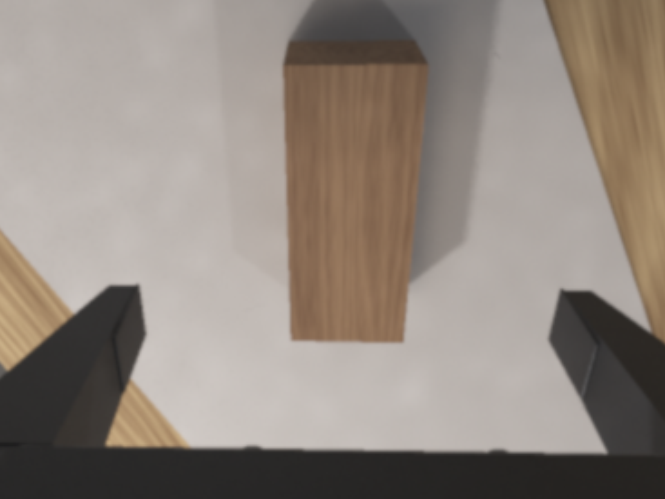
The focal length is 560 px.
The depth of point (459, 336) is 289 millimetres.
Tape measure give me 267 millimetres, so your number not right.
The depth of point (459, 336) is 267 millimetres.
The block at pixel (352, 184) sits 188 millimetres from the camera.
